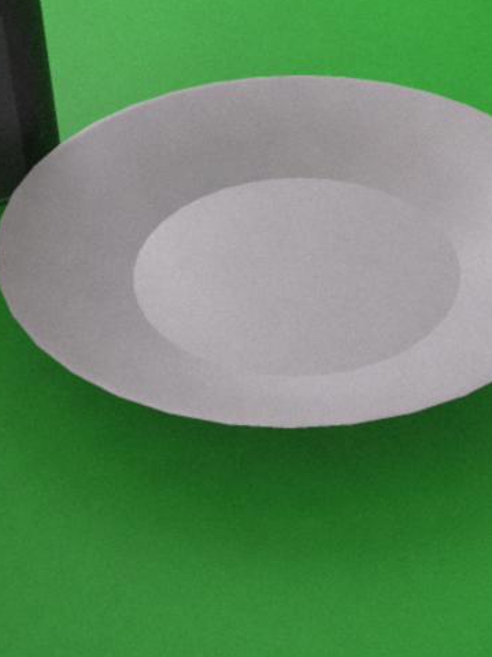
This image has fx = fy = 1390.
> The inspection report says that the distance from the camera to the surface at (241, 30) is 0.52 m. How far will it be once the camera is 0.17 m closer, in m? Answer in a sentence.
Going by the figure you gave, it's 0.35 m.
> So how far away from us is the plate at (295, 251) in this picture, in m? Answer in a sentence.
The depth is 0.404 m.
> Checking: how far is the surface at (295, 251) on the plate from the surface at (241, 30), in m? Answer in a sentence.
I get 0.147 m.
